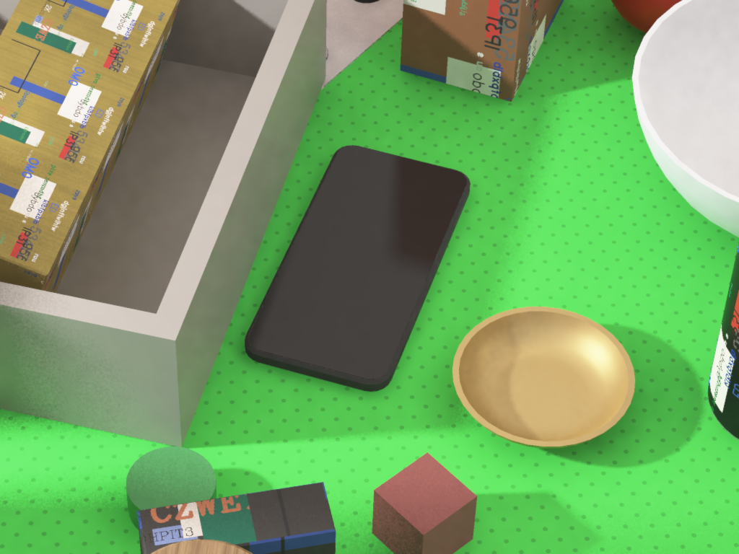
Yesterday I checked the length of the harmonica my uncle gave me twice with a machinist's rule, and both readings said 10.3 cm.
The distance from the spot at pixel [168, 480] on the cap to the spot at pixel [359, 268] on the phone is 16.2 cm.
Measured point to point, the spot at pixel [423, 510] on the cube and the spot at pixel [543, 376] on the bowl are 11.9 cm apart.
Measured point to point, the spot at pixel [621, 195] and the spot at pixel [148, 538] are 36.2 cm apart.
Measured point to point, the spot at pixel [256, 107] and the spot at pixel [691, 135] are 23.7 cm apart.
